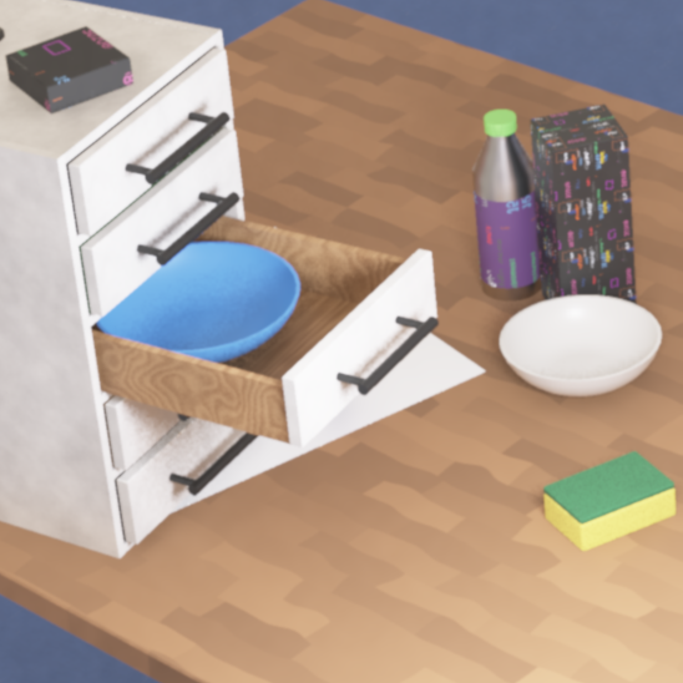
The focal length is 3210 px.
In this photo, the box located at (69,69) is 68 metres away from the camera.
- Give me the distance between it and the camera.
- About 2.75 metres, going by the photo. Is 68 metres a typo?
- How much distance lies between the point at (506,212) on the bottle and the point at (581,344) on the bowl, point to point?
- Somewhere around 0.15 metres.
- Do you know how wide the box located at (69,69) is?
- Looks like 0.09 metres.
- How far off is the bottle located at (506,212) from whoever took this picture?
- Estimated at 3.09 metres.
